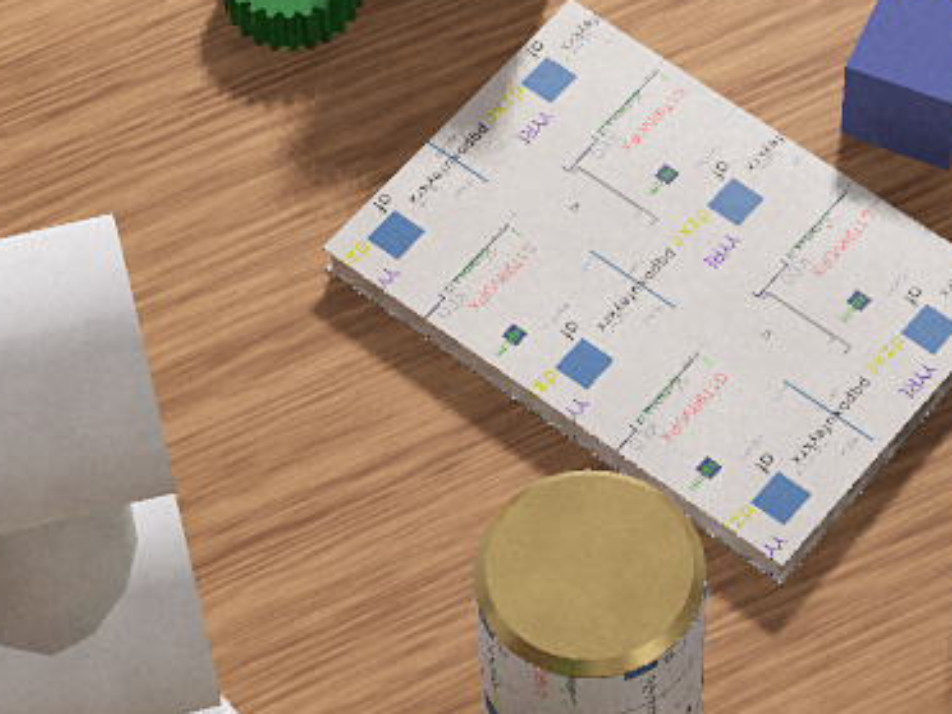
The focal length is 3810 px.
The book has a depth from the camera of 1.4 m.
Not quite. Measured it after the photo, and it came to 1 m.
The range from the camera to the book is 1 m.
